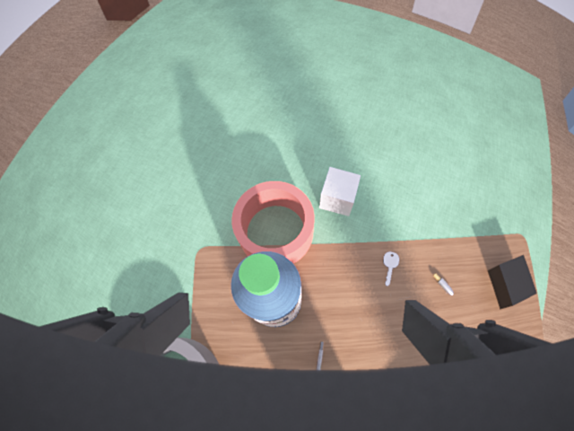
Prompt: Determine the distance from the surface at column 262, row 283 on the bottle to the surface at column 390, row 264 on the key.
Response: ~21.6 centimetres.

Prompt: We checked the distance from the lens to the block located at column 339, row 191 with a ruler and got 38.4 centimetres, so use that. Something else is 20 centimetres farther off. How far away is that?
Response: 58.4 centimetres.

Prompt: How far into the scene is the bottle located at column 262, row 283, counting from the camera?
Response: ~22.7 centimetres.

